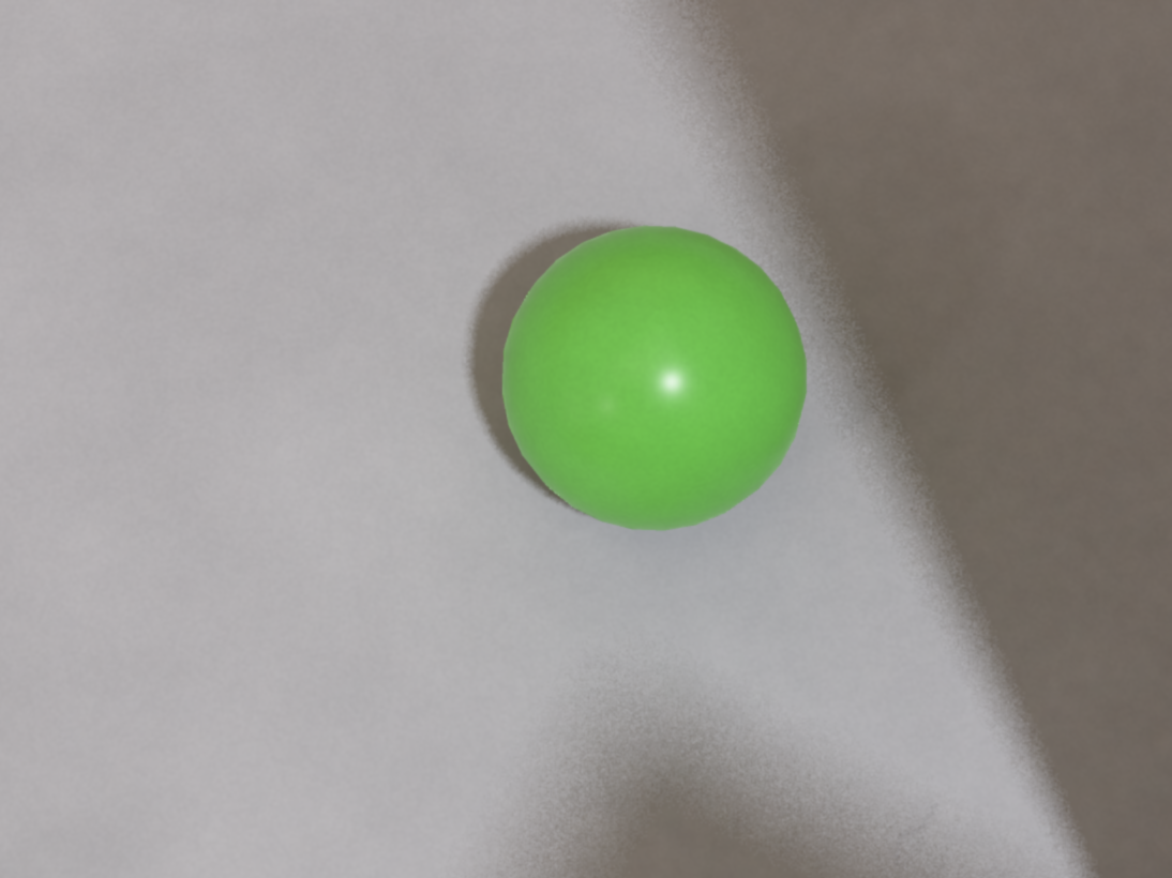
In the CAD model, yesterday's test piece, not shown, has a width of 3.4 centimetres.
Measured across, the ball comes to 3.9 centimetres.
